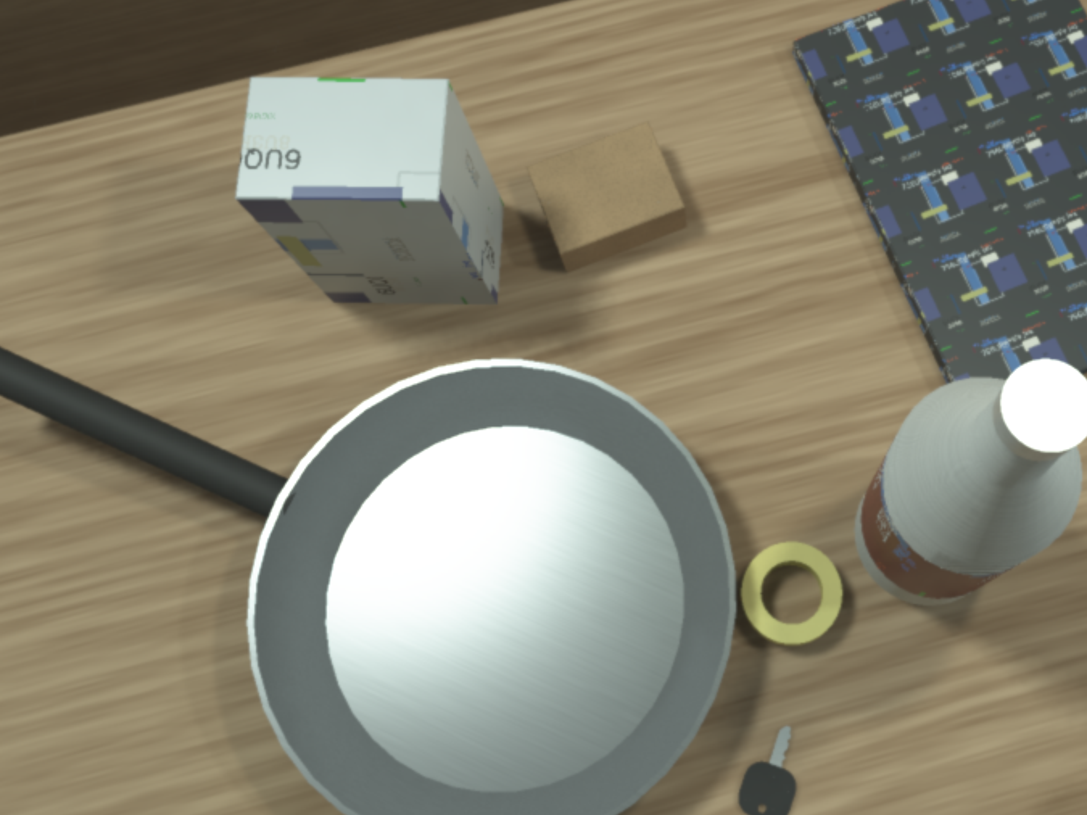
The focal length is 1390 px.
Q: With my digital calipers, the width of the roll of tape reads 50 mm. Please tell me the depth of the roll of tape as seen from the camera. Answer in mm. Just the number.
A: 711
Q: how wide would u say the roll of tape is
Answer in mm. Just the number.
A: 50
